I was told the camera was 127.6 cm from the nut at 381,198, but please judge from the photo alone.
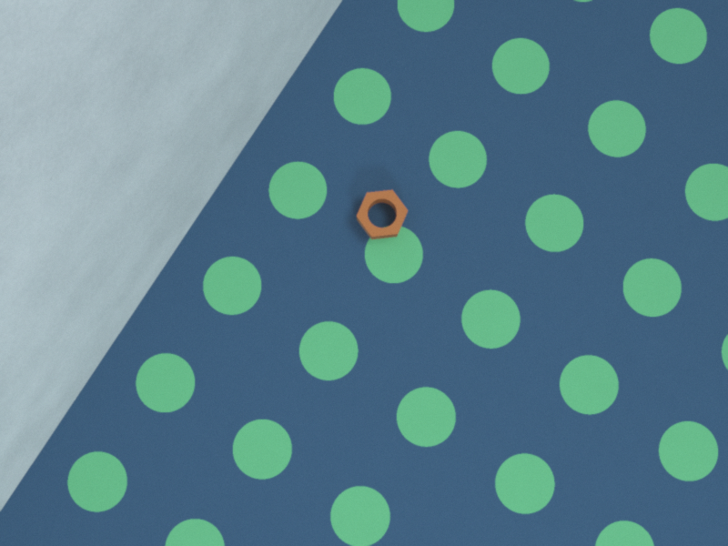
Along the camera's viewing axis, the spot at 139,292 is 29.3 cm out.
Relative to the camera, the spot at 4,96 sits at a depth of 15 cm.
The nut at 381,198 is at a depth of 29.7 cm.
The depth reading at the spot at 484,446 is 29.7 cm.
